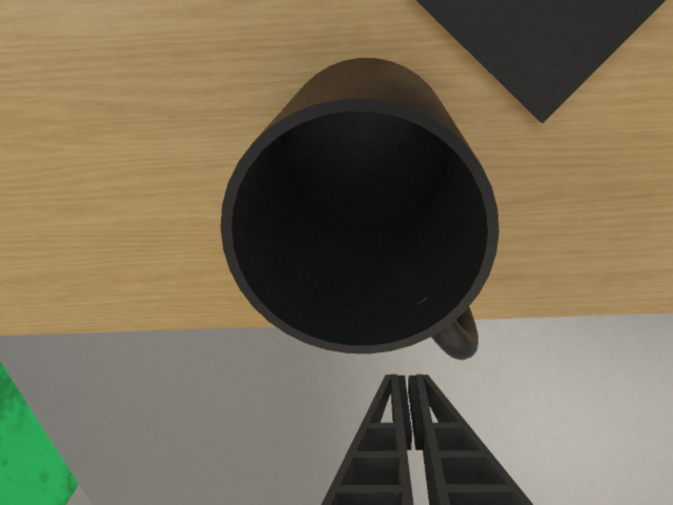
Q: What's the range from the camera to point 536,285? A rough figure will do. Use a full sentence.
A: The range from the camera to point 536,285 is 25 centimetres.
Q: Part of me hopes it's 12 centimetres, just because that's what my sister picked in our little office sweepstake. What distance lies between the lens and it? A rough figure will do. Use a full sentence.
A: The camera depth at point 536,285 is 25 centimetres.
